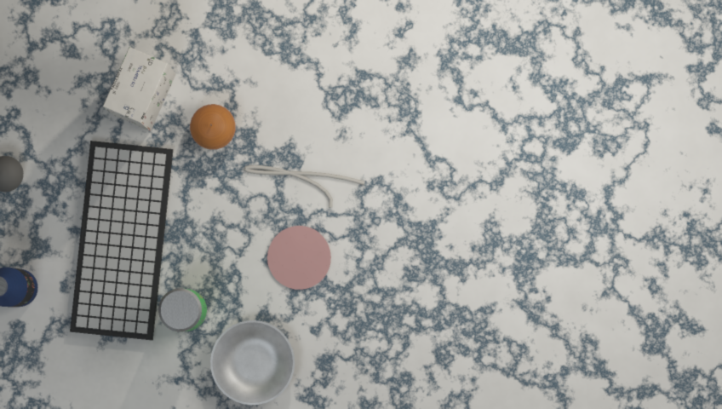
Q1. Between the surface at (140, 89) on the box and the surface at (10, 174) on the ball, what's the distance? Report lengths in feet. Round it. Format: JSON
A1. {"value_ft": 1}

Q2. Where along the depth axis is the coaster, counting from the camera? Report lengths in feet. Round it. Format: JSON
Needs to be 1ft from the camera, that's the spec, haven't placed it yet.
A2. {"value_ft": 12}

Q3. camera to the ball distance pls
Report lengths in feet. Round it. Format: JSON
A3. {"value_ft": 12}

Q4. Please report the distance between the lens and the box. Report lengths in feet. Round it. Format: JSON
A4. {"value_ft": 11}

